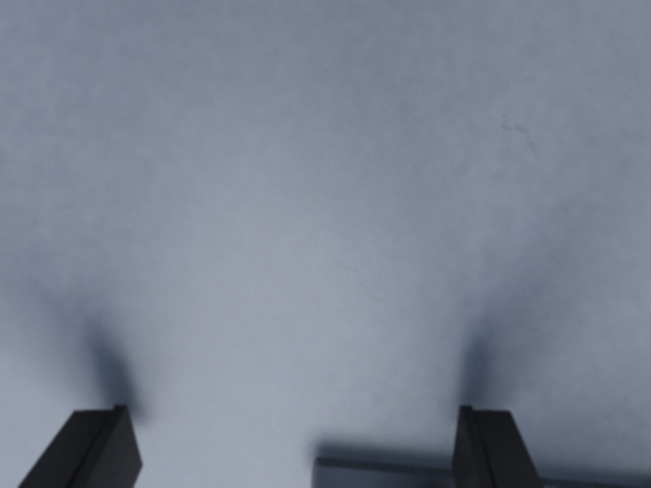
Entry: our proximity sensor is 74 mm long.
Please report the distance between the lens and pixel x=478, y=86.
72 mm.
